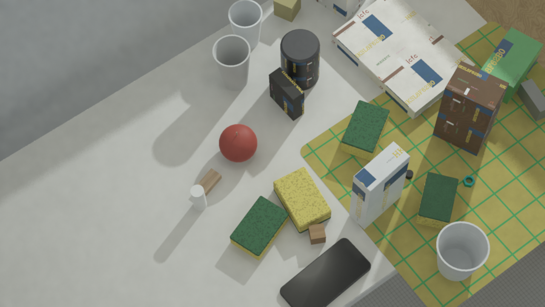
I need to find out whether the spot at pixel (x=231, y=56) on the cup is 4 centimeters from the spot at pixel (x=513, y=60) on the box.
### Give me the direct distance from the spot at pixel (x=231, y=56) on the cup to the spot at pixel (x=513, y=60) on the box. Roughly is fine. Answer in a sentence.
Measured point to point, the spot at pixel (x=231, y=56) on the cup and the spot at pixel (x=513, y=60) on the box are 53 centimeters apart.

